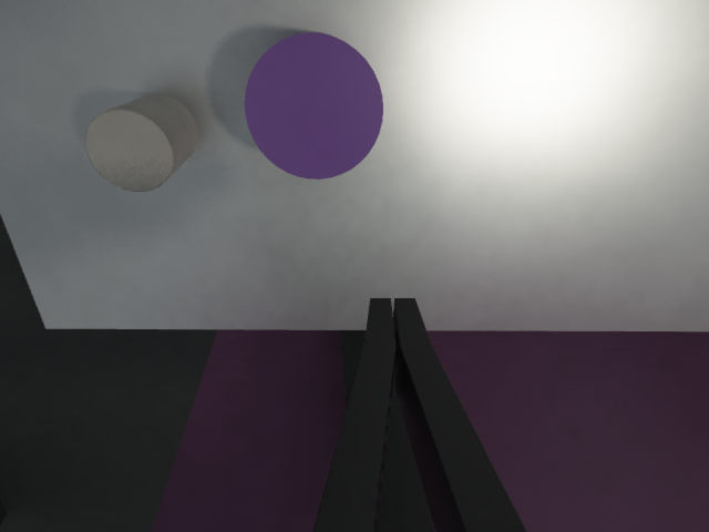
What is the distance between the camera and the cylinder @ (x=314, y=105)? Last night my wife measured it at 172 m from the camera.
Roughly 172 mm. The 172 m figure must have the wrong number or unit.

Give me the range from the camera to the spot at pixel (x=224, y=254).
About 253 mm.

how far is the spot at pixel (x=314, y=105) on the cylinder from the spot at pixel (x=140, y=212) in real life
About 130 mm.

